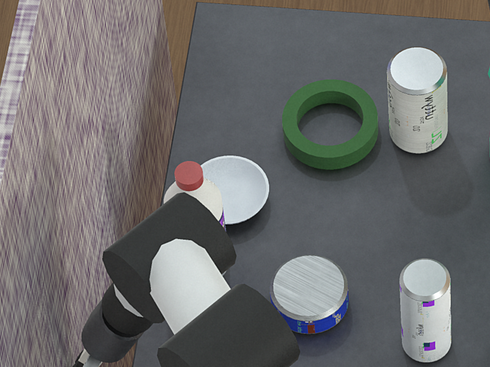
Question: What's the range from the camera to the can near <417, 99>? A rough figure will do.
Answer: 319cm

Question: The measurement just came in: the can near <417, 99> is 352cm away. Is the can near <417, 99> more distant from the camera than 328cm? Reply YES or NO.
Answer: YES

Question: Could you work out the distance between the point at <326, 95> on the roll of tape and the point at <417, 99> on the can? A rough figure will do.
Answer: 18cm

